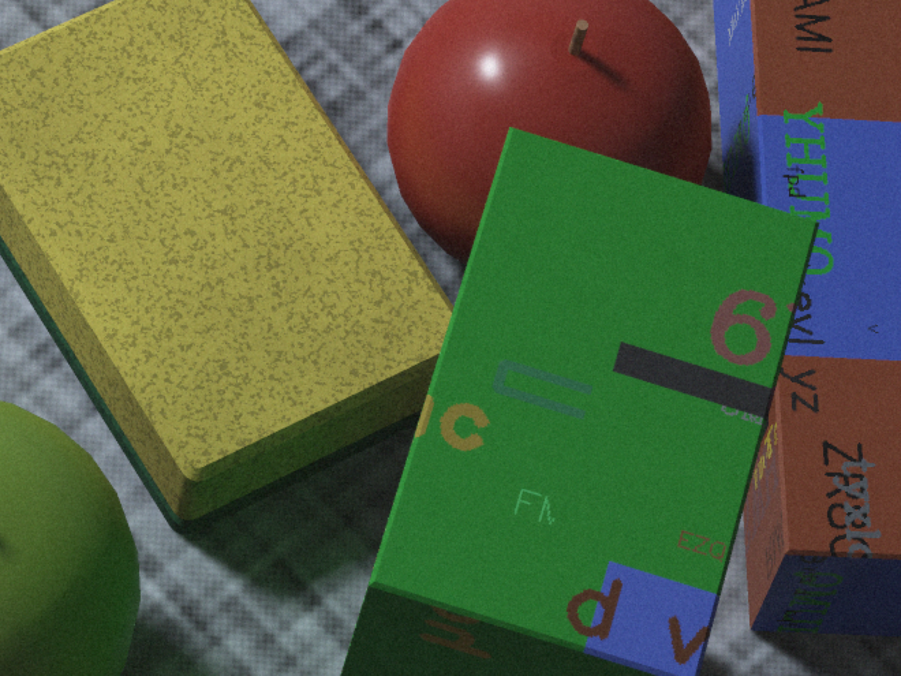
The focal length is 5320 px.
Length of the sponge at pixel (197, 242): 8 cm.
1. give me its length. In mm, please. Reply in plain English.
From what you told me, 80mm.
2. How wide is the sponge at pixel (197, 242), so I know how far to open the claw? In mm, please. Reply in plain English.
54mm wide.
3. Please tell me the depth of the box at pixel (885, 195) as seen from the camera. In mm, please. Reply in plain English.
That's 819mm.
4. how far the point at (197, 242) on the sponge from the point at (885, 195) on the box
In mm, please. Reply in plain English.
106mm
